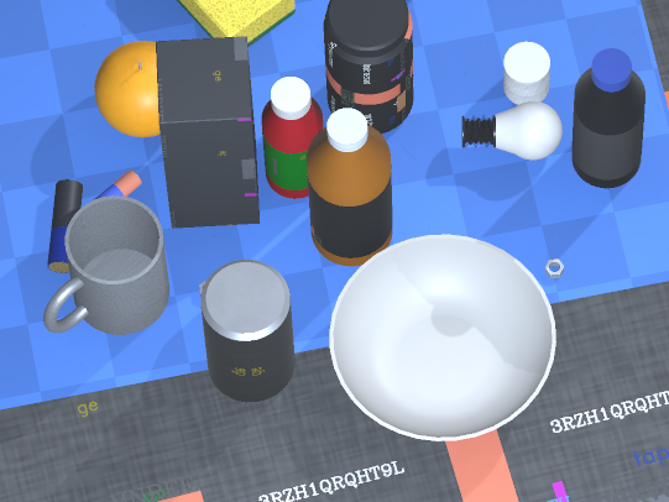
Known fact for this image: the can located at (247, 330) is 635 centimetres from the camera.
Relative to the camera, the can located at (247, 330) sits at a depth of 635 centimetres.
